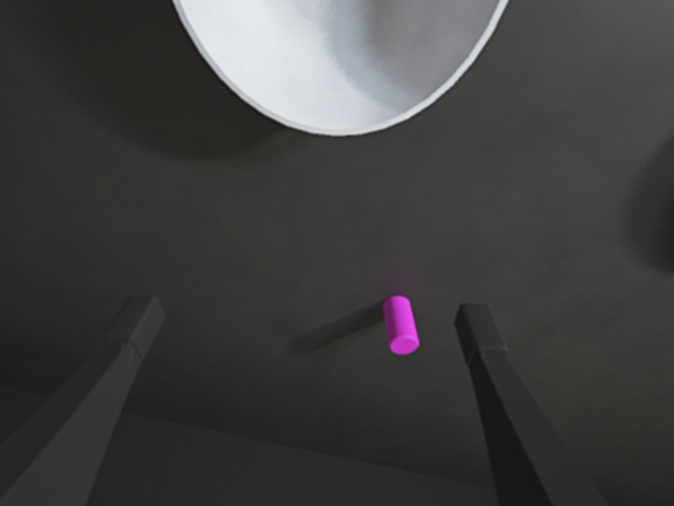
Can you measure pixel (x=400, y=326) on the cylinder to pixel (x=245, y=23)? 240 millimeters.
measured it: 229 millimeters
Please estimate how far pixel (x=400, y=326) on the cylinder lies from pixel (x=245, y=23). 229 millimeters.
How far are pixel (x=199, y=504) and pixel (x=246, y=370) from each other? 179 millimeters.
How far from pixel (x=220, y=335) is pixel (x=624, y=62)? 370 millimeters.
